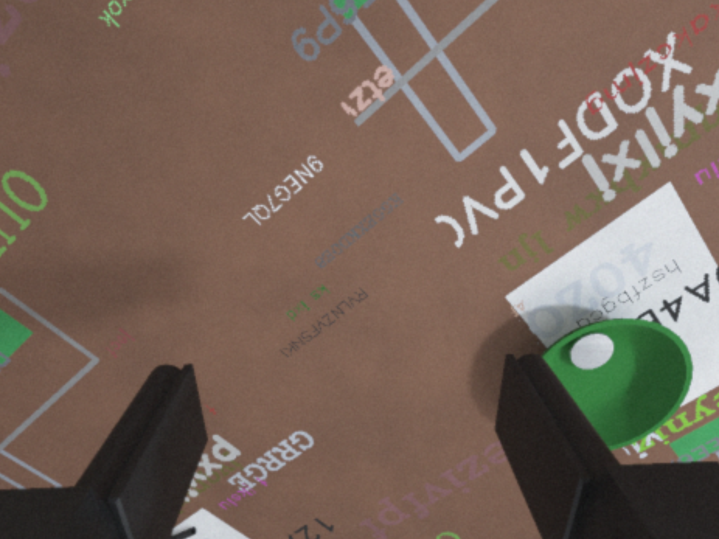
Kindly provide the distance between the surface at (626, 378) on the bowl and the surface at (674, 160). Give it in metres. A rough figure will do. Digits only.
0.11
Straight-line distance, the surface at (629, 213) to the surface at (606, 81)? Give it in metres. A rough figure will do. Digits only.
0.06
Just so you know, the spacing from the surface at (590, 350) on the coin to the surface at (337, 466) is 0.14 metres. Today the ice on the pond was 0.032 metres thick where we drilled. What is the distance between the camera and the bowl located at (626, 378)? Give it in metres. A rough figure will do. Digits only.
0.2
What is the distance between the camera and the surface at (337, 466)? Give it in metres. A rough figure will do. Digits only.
0.23
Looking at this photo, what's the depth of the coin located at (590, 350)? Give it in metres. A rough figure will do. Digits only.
0.19
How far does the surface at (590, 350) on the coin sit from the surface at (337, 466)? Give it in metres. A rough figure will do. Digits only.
0.14
